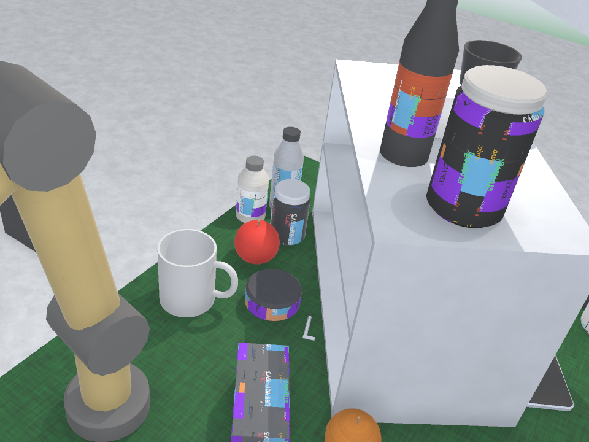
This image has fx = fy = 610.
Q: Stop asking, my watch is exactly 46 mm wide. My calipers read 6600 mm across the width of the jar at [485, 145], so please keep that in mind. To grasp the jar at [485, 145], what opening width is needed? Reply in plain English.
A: It looks closer to 82 mm, so I'd double-check that 6600 mm.
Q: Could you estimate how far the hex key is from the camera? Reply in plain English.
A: Its depth is about 899 mm.
